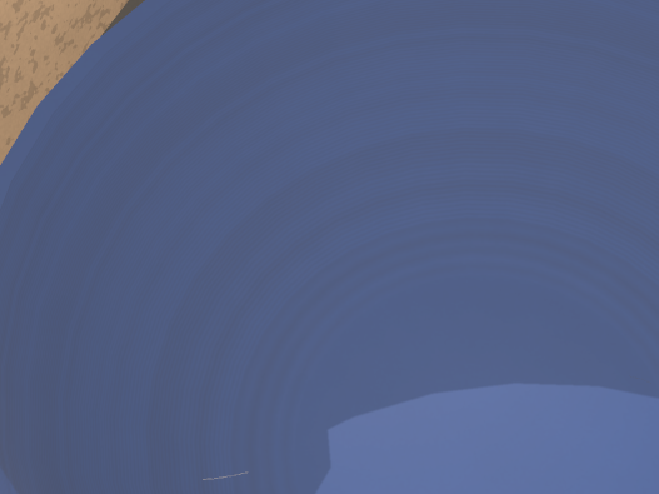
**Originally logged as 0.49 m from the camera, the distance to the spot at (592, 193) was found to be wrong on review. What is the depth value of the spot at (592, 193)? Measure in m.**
0.291

